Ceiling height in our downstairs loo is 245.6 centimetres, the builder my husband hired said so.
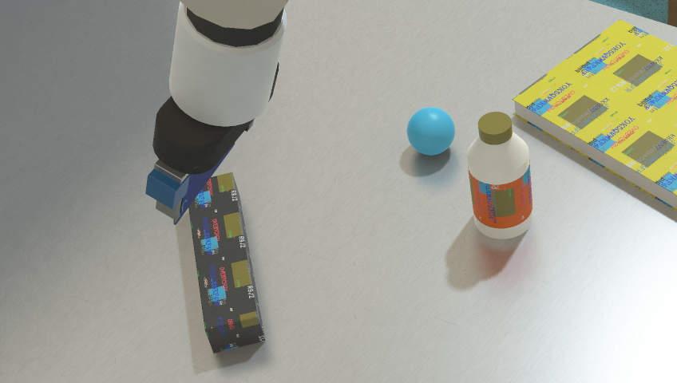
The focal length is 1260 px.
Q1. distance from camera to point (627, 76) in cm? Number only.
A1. 129.9

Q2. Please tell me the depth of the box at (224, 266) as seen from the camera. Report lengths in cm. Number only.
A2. 118

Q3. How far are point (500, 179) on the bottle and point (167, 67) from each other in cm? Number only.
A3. 49.2

